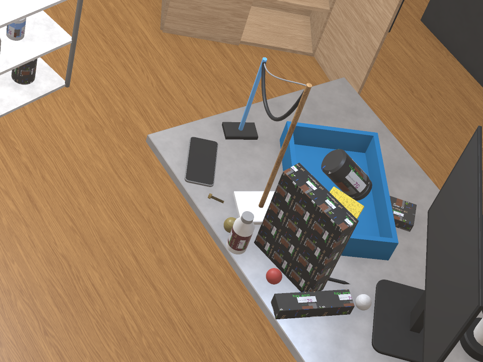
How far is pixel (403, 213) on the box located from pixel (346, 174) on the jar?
0.2 meters

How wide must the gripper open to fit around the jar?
0.08 meters

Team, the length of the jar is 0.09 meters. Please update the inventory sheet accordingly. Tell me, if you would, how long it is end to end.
0.09 meters

